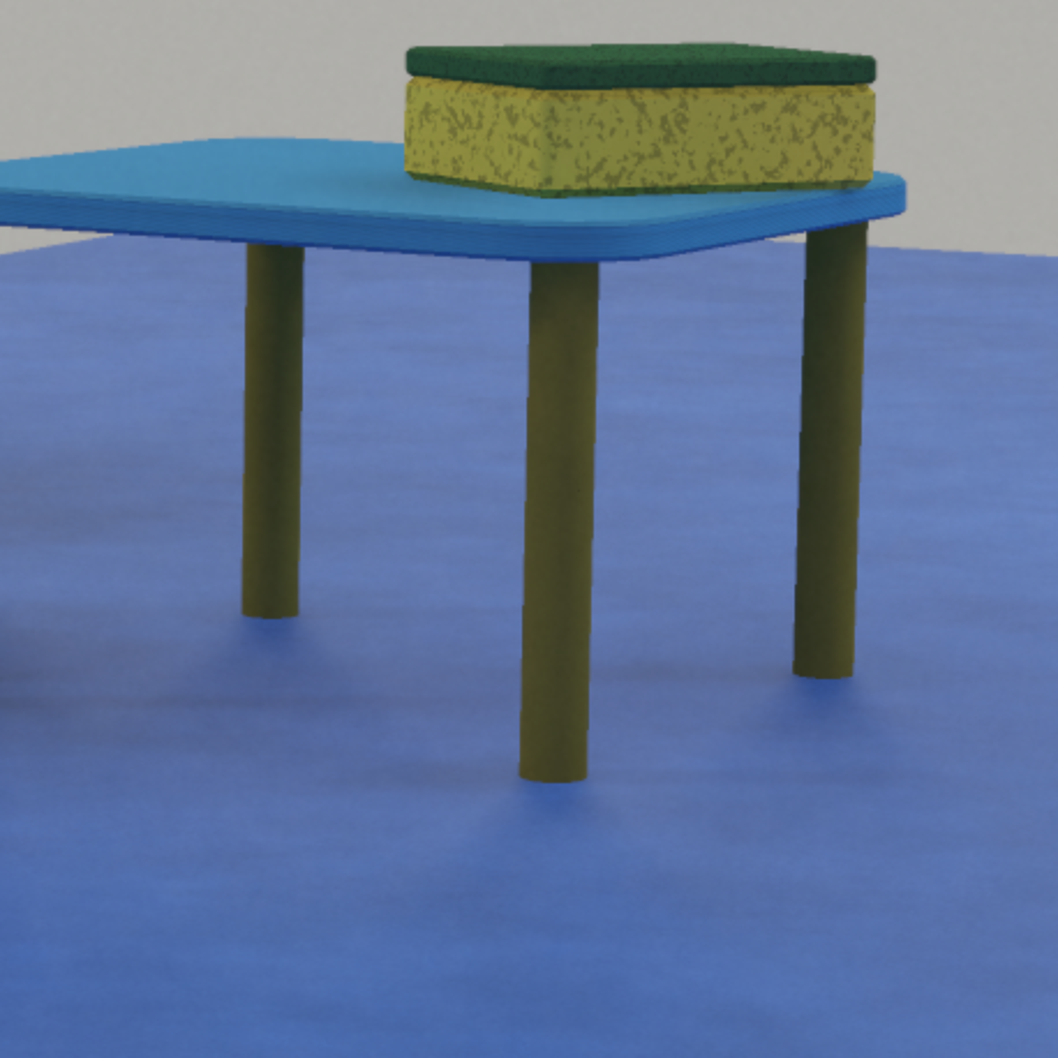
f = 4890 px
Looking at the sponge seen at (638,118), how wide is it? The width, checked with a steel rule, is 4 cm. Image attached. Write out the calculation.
True size = 4.0 cm (your figure)
Answer: 4.0 cm
